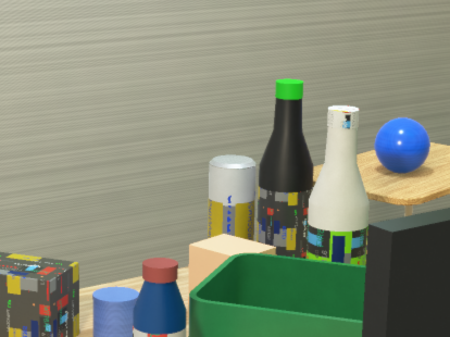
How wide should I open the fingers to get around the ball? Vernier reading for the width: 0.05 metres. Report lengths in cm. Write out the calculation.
Physical size ≈ 5.0 cm (from the question)
No estimate is needed, so the answer is 5.0 cm.
